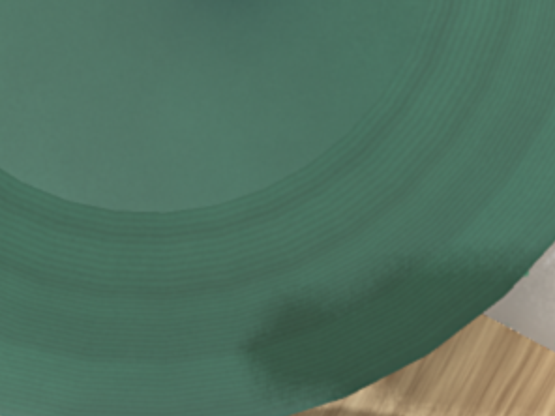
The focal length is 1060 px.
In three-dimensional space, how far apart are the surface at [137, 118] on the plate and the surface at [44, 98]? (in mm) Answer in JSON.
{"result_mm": 26}

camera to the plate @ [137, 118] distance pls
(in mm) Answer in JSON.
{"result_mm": 285}

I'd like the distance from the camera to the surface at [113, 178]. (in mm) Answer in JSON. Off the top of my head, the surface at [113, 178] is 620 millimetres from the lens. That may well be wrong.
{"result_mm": 286}

